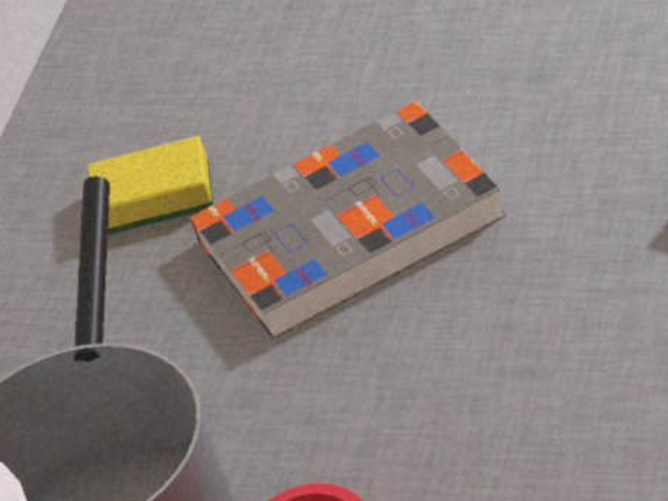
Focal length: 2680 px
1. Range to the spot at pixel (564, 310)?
around 2.12 meters
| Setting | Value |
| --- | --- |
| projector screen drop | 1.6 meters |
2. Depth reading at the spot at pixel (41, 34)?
around 3.99 meters
